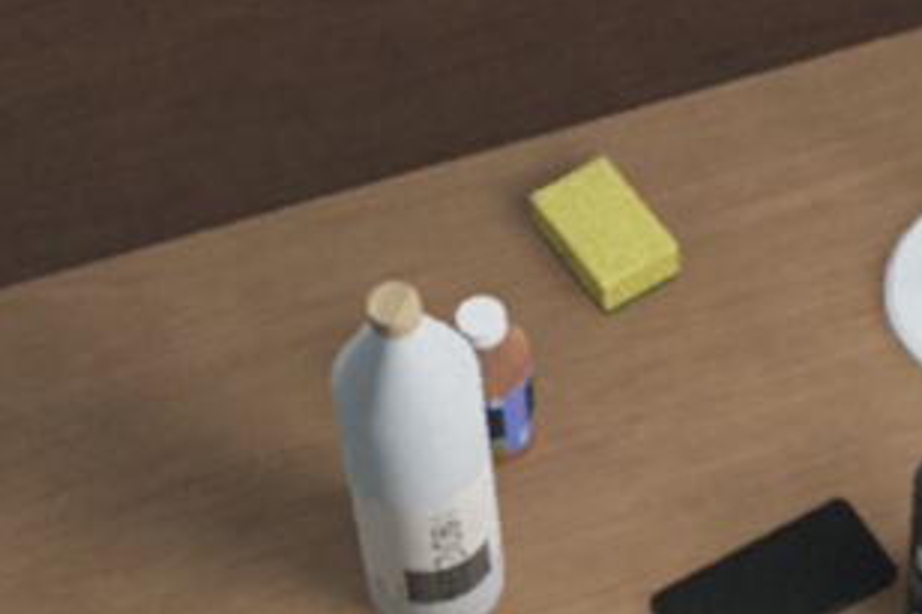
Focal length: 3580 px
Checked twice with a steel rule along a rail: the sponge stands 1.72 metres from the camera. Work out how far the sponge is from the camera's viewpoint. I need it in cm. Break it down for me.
Depth = 172.0 cm, as given
No estimate is needed, so the answer is 172.0 cm.
